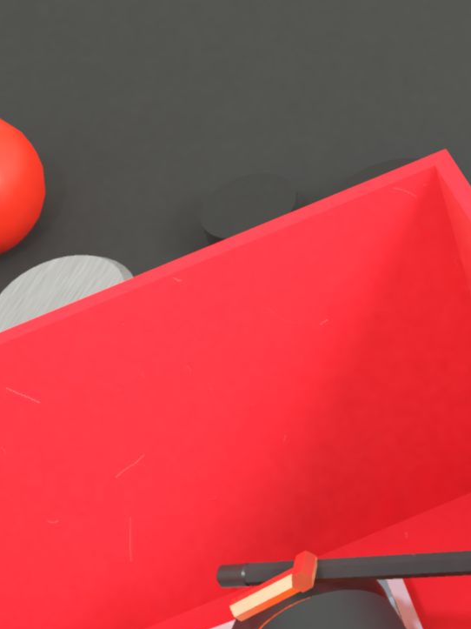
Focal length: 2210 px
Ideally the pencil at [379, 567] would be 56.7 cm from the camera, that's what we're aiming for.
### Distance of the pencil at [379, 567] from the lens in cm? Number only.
79.6

